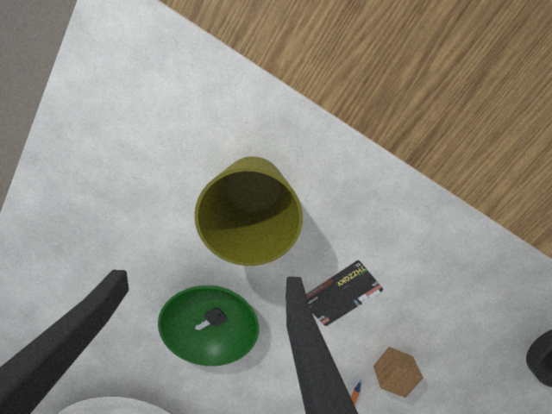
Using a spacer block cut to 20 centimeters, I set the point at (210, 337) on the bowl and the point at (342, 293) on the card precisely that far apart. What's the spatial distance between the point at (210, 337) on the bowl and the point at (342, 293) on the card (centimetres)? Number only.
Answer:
20
